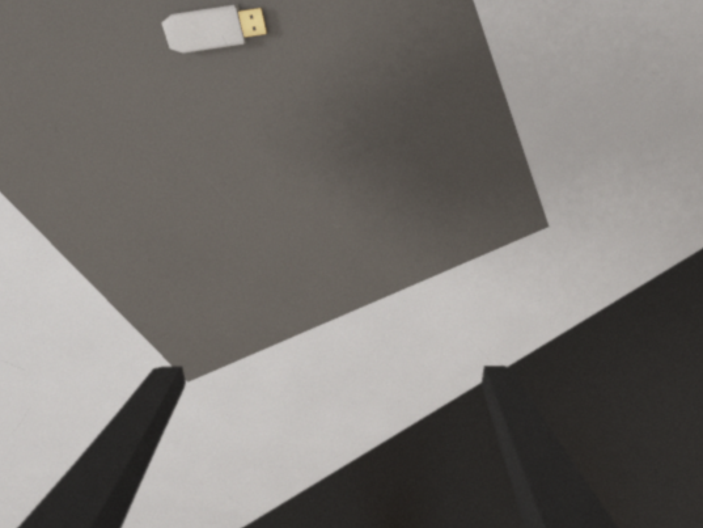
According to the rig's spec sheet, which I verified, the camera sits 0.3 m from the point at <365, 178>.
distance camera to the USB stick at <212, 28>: 0.25 m.
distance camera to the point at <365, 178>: 0.3 m.
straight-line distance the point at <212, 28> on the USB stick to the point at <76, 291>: 0.21 m.
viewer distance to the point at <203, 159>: 0.29 m.
